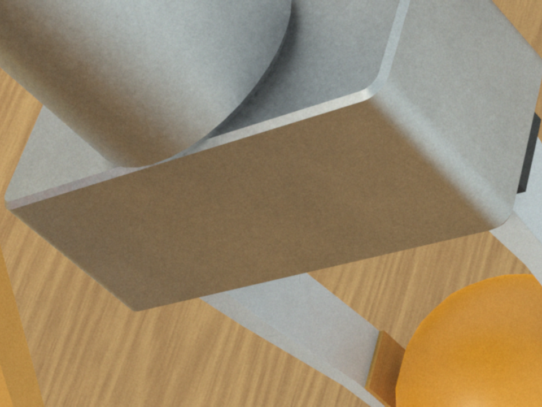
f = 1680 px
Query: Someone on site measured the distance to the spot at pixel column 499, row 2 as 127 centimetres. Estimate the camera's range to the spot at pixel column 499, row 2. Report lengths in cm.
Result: 127 centimetres
